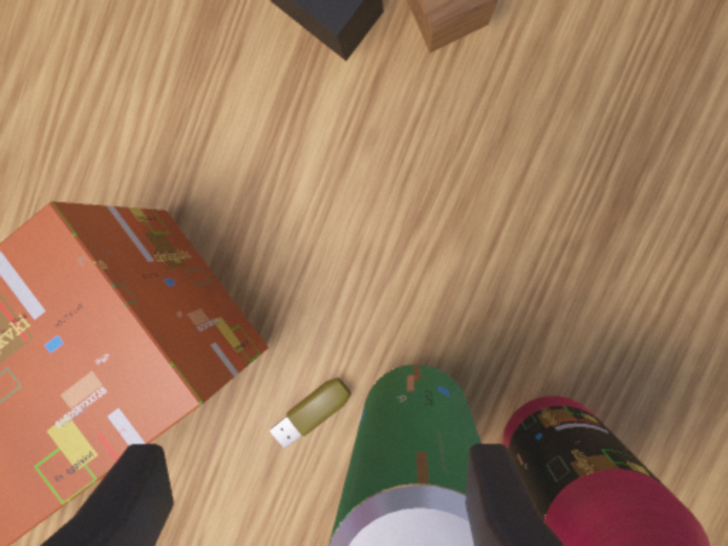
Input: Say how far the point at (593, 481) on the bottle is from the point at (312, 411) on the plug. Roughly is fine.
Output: About 0.14 m.
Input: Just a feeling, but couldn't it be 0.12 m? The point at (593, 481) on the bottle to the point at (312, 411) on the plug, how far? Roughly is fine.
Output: About 0.14 m.
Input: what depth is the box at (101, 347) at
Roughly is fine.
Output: About 0.19 m.
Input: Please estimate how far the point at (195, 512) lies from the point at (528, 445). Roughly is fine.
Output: About 0.18 m.
